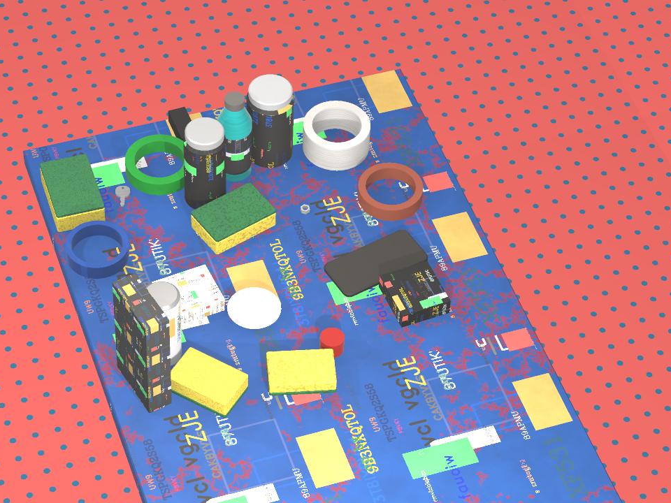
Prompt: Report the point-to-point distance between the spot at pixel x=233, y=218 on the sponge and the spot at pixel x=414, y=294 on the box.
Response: A straight line from the spot at pixel x=233, y=218 on the sponge to the spot at pixel x=414, y=294 on the box would be 1 ft long.

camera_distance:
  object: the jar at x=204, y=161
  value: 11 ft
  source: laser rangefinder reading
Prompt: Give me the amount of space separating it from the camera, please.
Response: The jar at x=204, y=161 has a depth from the camera of 11 ft.

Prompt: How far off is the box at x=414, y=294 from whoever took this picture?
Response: The z-distance from the camera to the box at x=414, y=294 is 10.9 ft.

